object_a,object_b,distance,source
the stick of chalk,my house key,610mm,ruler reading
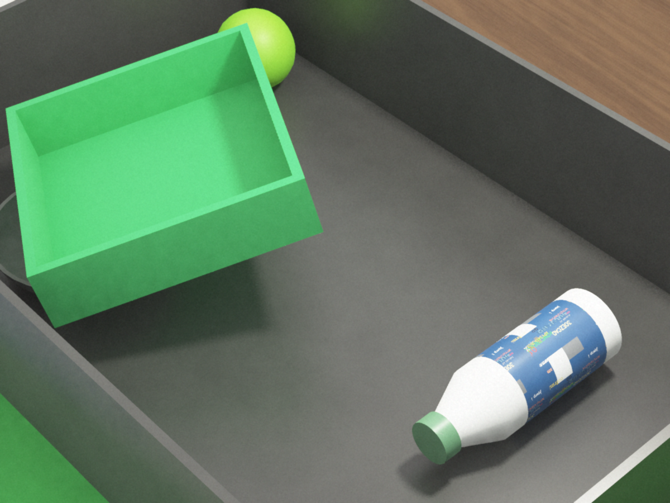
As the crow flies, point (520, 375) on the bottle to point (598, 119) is 199mm.
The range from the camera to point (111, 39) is 1200mm.
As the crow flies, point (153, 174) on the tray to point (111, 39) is 187mm.
